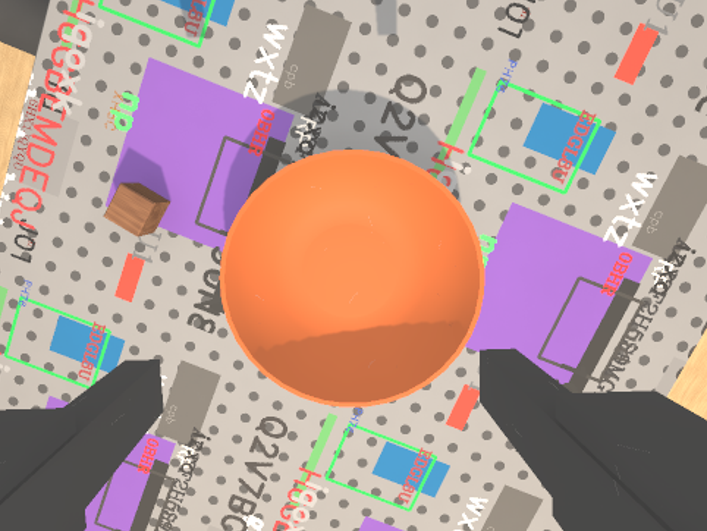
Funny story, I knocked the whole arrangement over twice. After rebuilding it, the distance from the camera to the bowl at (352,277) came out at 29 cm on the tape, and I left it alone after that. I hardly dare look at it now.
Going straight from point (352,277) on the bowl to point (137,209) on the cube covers 15 cm.
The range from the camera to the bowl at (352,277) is 29 cm.
